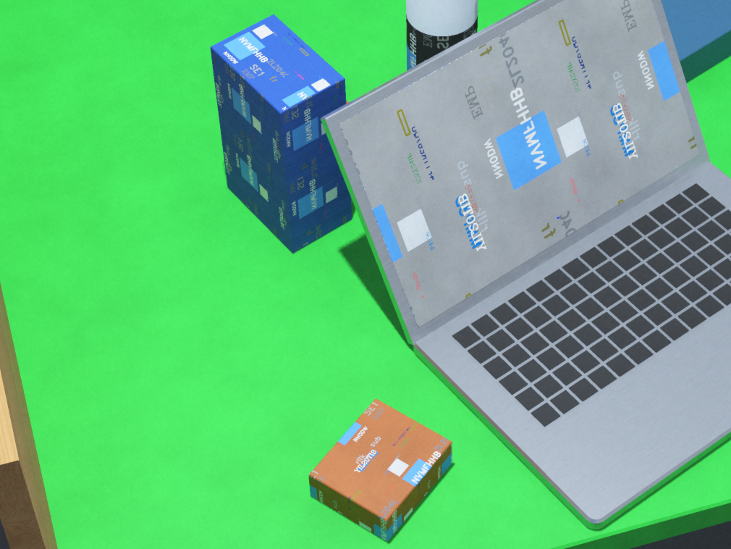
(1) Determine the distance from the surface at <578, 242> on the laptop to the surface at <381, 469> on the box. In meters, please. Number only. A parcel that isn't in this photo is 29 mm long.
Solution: 0.28
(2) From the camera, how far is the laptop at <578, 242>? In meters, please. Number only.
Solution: 1.49
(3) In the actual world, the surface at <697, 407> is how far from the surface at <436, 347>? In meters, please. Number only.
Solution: 0.21
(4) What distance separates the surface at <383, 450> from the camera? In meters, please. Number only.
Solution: 1.34
